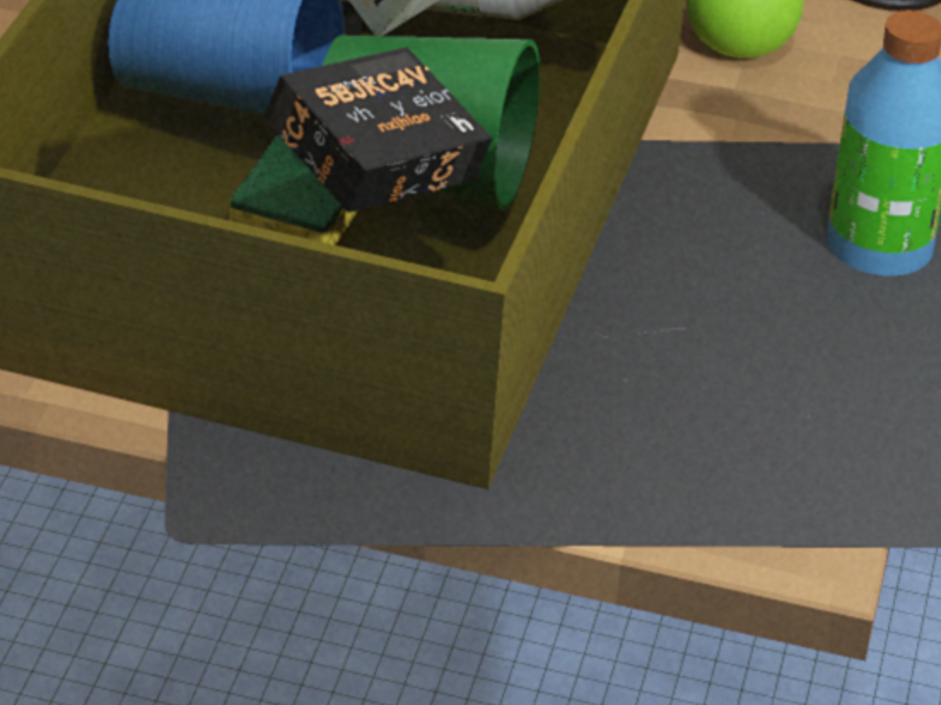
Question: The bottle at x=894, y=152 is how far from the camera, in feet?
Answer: Close to 5.5 feet.

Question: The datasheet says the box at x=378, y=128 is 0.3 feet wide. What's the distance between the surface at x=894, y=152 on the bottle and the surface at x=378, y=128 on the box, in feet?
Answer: It comes to 0.9 feet.

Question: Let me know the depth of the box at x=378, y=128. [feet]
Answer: Depth: 5.3 feet.

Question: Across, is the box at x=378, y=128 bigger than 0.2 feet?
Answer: yes

